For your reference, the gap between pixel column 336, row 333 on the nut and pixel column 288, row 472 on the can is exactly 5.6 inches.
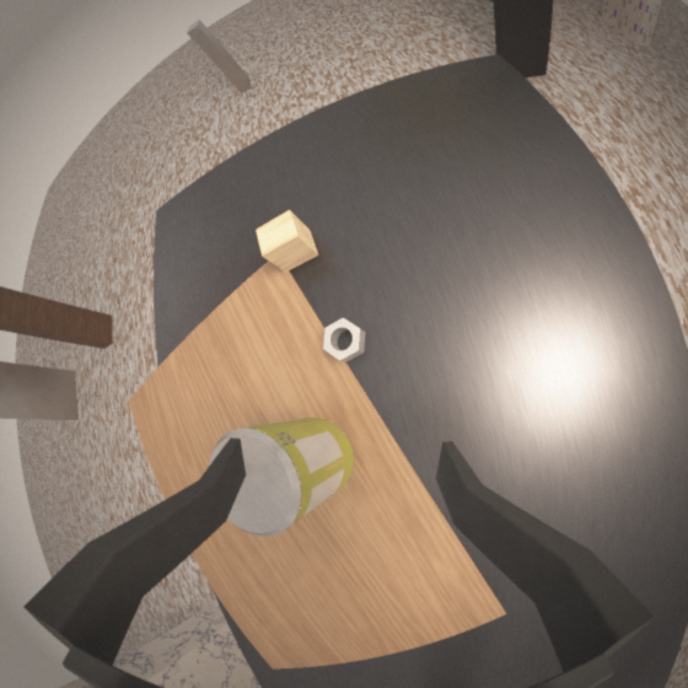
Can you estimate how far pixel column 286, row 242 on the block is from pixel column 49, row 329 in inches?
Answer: Approximately 63.6 inches.
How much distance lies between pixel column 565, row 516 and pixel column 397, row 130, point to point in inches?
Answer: Approximately 17.1 inches.
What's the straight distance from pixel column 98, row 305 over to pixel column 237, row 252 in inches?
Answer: Approximately 75.2 inches.
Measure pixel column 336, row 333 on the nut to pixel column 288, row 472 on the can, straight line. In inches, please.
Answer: 5.6 inches.
